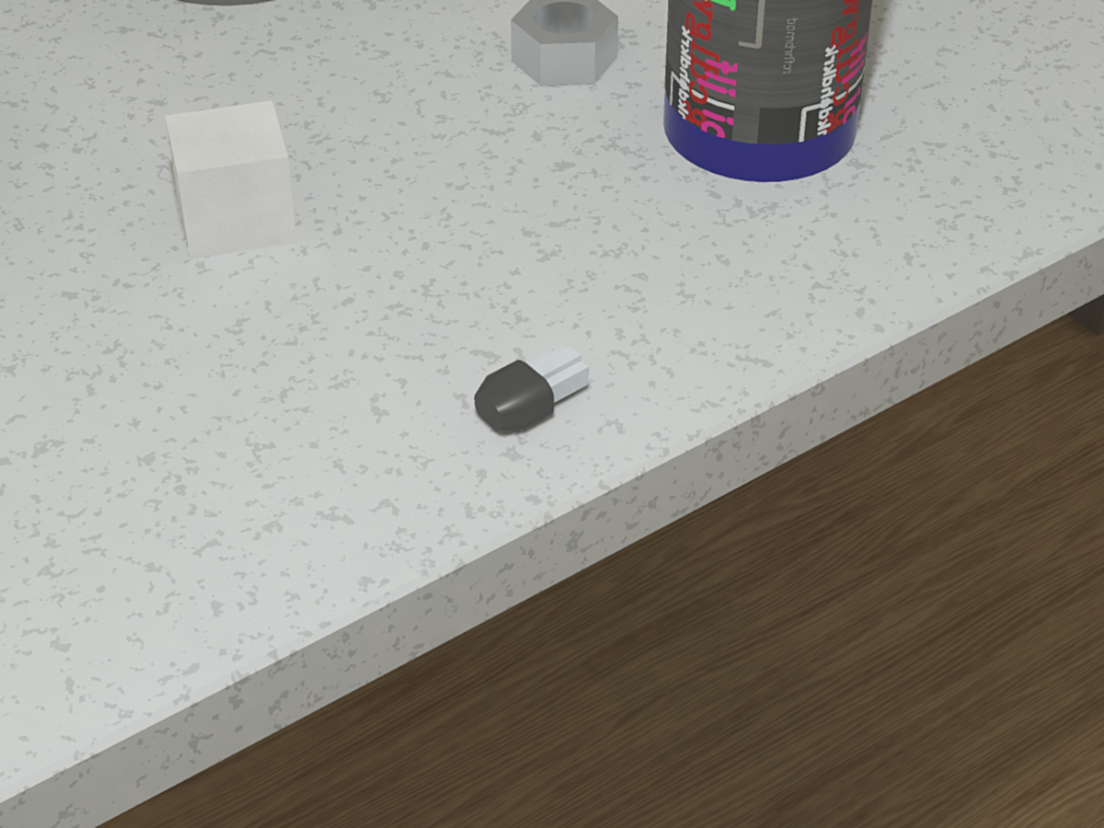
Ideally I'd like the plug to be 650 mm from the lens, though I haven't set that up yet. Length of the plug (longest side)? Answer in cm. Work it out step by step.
Distance from the camera: about 59.2 cm
Endpoints: (479, 416), (582, 361)
Apparent span = sqrt((582 - 479)^2 + (416 - 361)^2) = 117 px
Focal length: about 2100 px
True span = distance from the camera * apparent span / focal length = 59.2 * 117 / 2100 = 3.3 cm
